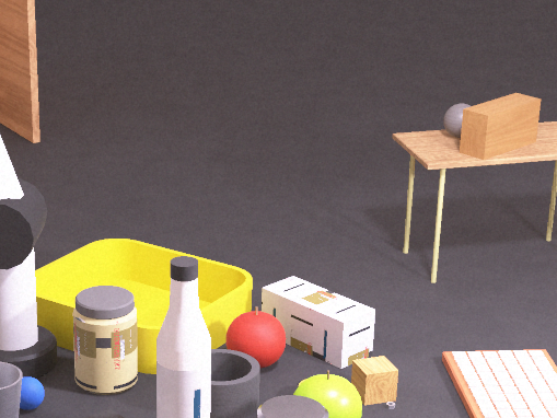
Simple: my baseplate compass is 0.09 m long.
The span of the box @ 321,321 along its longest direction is 0.16 m.
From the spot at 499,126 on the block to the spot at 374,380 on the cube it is 0.47 m.
